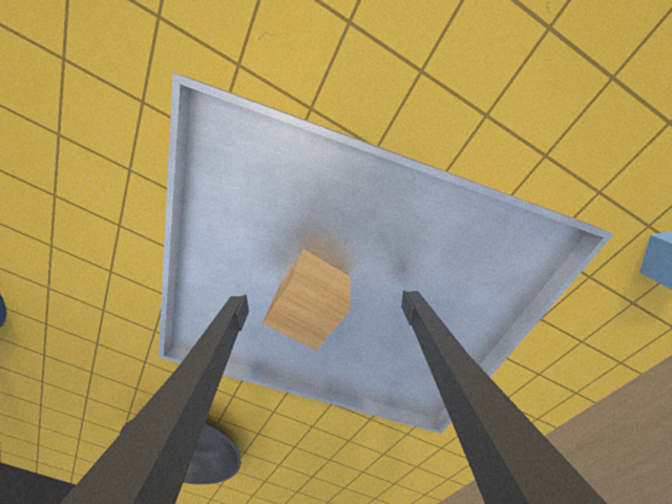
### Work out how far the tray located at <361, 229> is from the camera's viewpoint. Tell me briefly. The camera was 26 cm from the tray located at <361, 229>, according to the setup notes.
No need to estimate: it's 26 cm.

